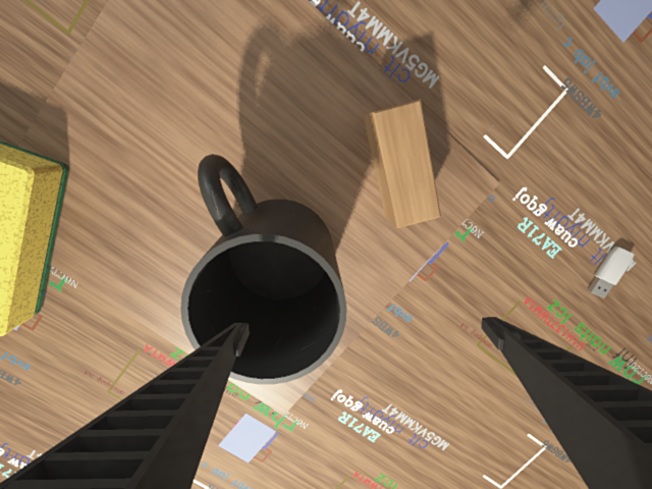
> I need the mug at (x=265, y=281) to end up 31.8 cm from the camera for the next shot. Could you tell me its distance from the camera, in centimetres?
25.8 cm
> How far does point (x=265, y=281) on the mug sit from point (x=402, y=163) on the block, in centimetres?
12.1 cm
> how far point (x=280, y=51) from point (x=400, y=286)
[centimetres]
17.2 cm
